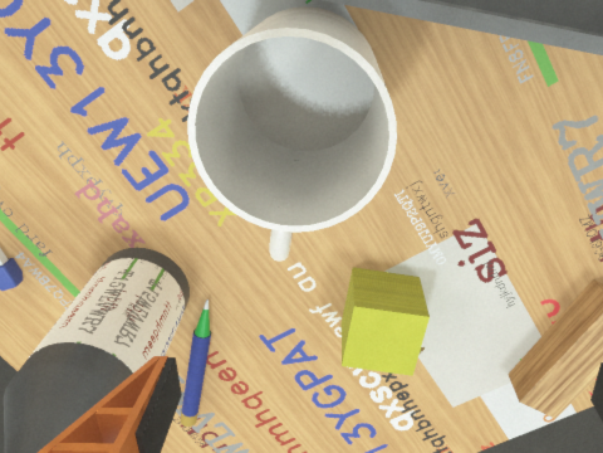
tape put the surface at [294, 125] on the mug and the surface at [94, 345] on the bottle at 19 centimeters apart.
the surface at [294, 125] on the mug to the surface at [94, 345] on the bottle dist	19 centimeters
